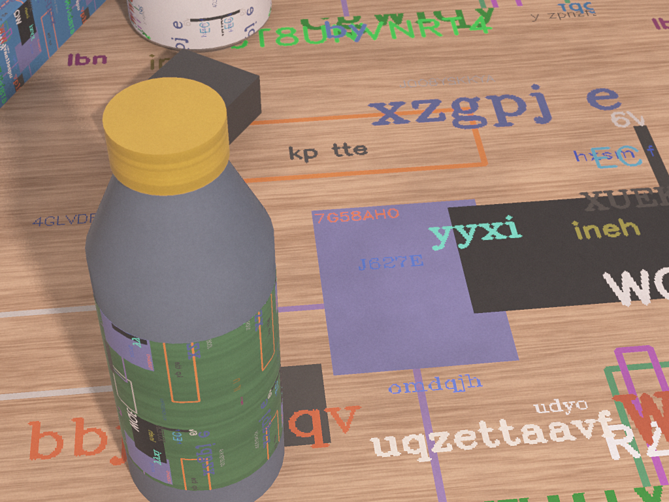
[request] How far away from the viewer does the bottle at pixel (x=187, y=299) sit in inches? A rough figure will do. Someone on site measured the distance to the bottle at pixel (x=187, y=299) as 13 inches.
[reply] 13
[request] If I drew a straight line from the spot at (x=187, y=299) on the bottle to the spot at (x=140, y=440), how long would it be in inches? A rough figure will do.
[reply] 3
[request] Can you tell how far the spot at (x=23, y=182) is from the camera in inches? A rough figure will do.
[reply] 21
